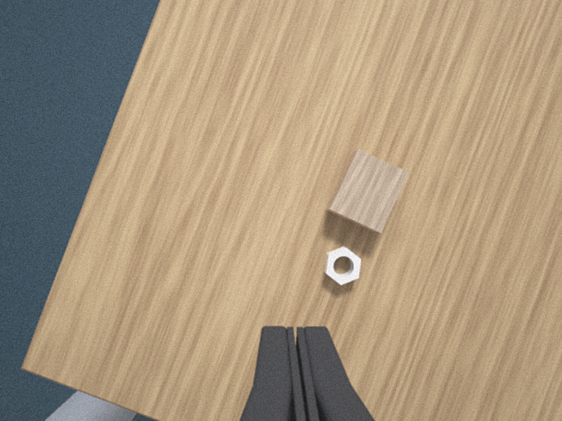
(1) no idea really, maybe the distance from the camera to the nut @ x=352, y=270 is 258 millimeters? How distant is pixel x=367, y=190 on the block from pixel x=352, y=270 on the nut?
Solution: around 48 millimeters
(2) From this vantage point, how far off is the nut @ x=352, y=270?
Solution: around 252 millimeters
